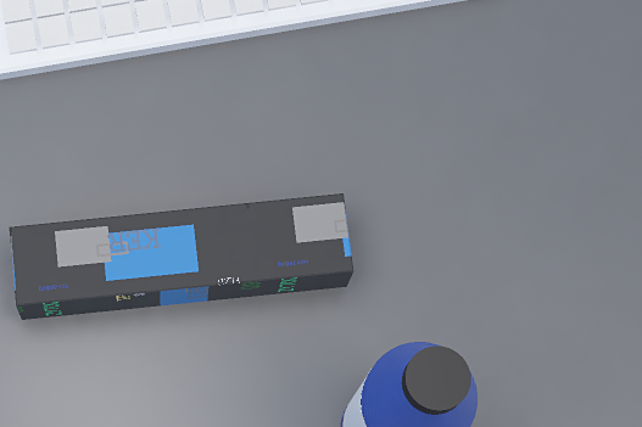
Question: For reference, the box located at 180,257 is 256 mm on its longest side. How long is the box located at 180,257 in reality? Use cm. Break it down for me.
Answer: Physical size = 25.6 cm, as given
There's nothing to calculate: the length is 25.6 cm.
